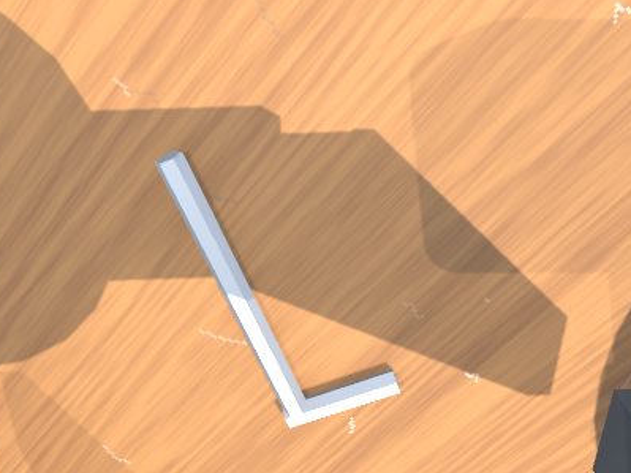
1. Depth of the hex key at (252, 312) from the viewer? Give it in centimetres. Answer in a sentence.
The depth of the hex key at (252, 312) is 11cm.
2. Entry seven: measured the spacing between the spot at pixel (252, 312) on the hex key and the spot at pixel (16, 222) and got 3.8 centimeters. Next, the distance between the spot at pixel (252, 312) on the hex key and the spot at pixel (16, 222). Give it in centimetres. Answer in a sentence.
The straight-line distance between the spot at pixel (252, 312) on the hex key and the spot at pixel (16, 222) is 3.8cm.
